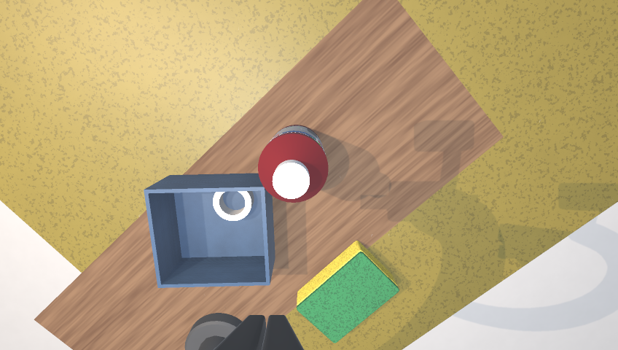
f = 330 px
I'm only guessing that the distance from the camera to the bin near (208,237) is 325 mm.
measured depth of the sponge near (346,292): 408 mm.
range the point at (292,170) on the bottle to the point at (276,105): 158 mm.
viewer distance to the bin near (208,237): 428 mm.
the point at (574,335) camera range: 1491 mm.
